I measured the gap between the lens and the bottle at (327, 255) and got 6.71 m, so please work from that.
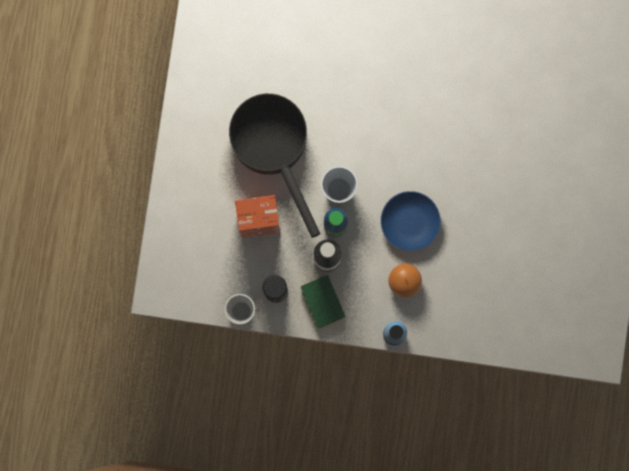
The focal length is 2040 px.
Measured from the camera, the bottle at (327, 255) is 6.71 m away.
